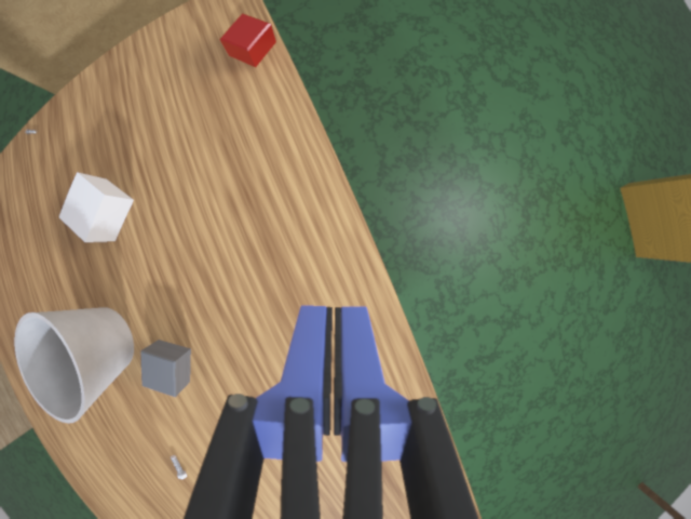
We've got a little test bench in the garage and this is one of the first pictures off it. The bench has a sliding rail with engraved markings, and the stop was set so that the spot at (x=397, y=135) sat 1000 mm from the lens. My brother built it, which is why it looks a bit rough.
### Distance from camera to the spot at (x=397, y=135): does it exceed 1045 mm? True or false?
false

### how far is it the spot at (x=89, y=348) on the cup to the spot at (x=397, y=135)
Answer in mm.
1028 mm

